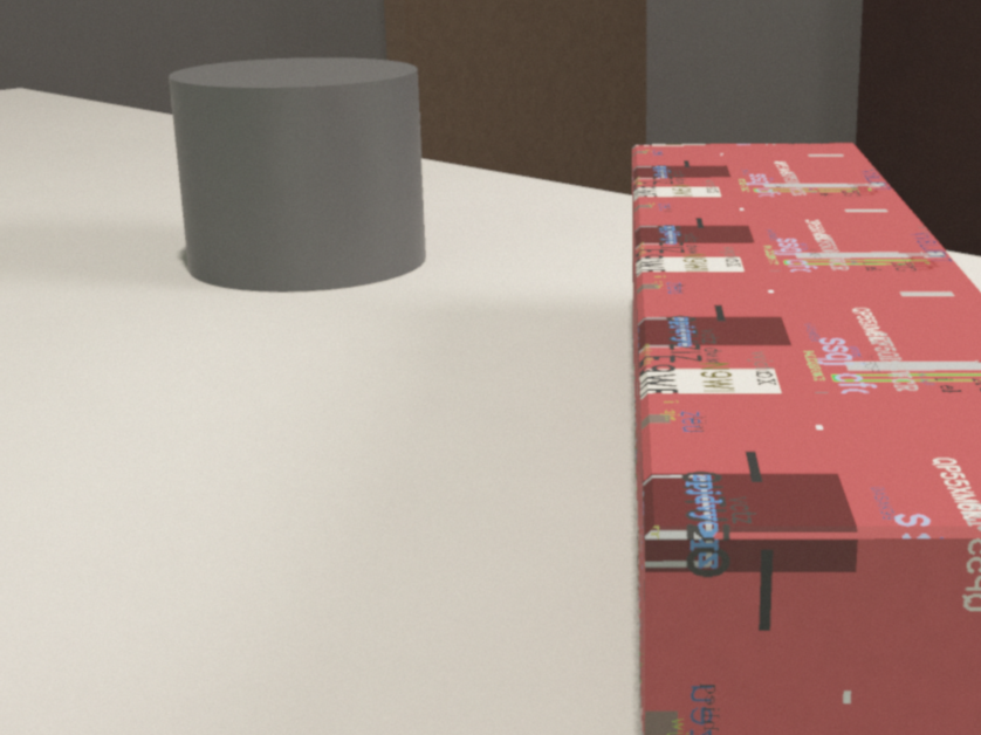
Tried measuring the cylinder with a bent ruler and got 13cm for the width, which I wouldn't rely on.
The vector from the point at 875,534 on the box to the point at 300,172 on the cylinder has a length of 23.1cm.
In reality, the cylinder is 5.5cm wide.
